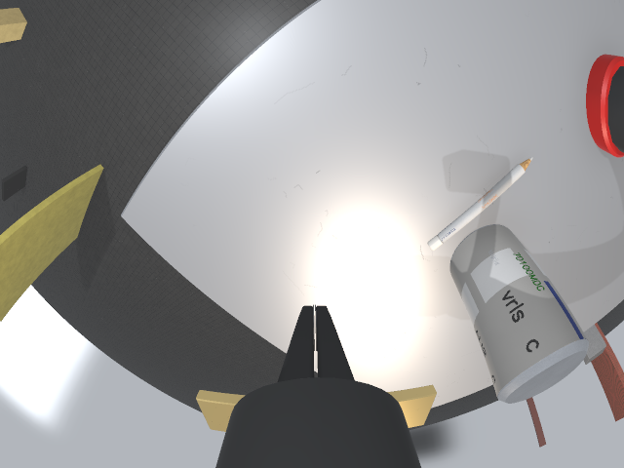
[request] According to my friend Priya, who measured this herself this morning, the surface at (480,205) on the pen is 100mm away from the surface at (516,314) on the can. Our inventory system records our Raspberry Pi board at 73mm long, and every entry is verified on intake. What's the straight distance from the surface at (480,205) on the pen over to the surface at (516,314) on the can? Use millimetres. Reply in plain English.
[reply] That's given as 100mm.
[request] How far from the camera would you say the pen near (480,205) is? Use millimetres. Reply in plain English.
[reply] That's 193mm.
